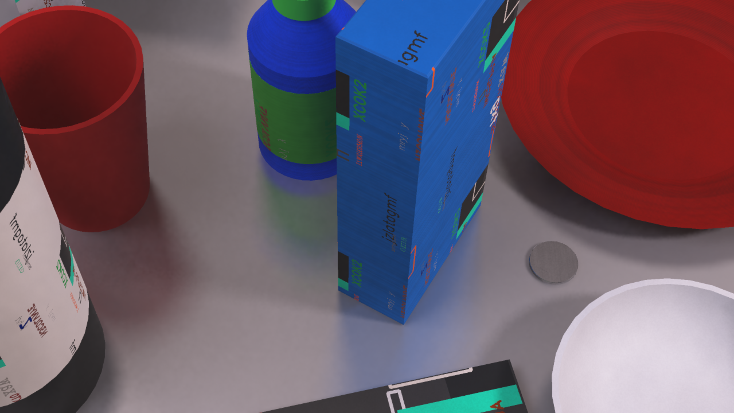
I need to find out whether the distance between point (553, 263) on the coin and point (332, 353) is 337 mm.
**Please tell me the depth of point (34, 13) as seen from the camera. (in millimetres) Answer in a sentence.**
It's 501 mm away.

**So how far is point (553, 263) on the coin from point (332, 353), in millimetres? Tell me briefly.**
Roughly 123 mm in a straight line.

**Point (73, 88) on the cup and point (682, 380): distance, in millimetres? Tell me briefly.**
Roughly 333 mm.

